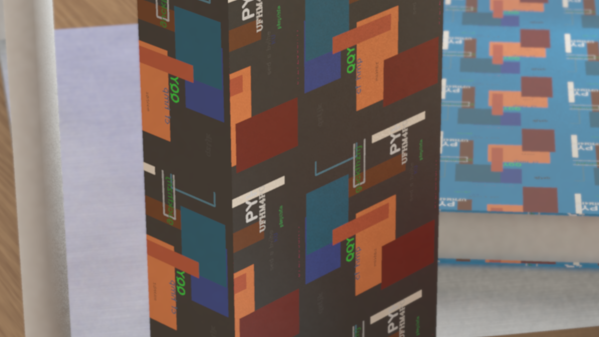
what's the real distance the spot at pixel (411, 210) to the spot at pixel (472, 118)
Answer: 195mm
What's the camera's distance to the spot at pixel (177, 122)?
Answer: 654mm
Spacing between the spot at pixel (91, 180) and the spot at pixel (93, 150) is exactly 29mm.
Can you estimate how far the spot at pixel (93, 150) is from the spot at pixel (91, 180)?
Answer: 29mm
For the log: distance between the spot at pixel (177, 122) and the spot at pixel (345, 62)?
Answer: 55mm
